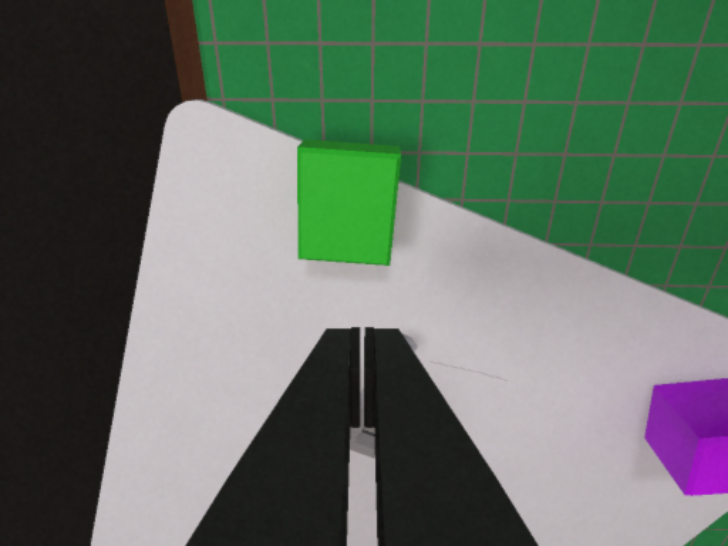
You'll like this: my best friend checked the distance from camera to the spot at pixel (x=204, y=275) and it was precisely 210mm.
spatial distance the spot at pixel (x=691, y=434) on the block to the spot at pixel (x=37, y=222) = 812mm.
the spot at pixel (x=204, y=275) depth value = 210mm.
